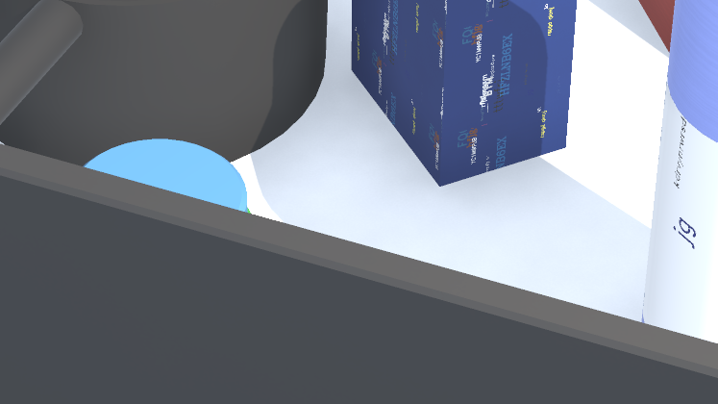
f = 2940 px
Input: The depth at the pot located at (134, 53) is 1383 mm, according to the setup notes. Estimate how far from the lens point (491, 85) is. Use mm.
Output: 1406 mm
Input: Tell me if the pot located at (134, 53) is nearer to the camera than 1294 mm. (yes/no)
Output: no
